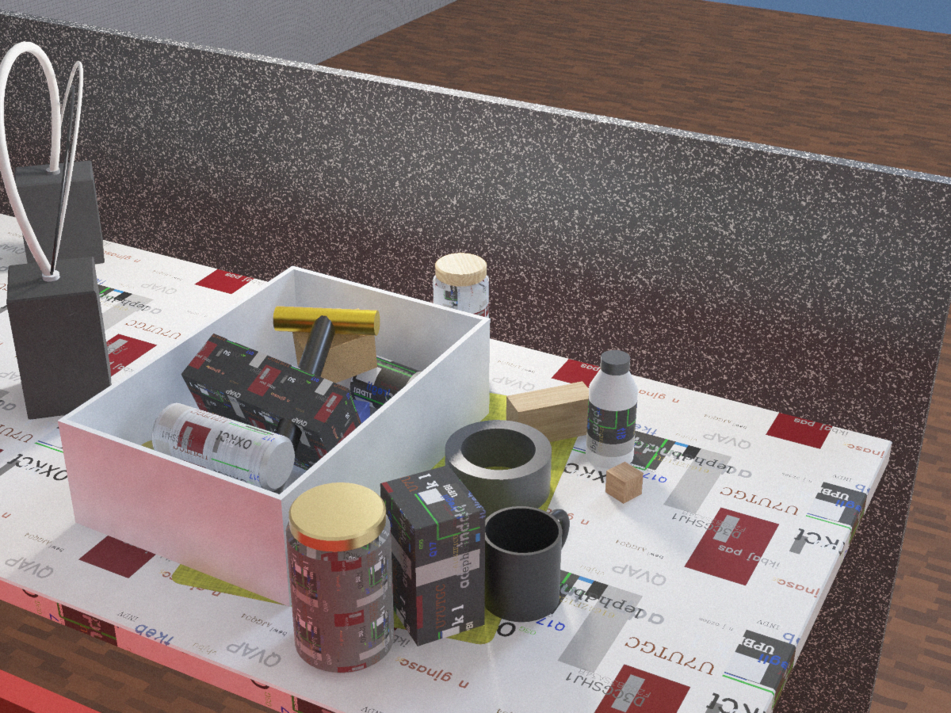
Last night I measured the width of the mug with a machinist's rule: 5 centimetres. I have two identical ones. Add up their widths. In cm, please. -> 10 centimetres
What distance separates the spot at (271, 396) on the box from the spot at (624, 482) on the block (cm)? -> about 27 centimetres
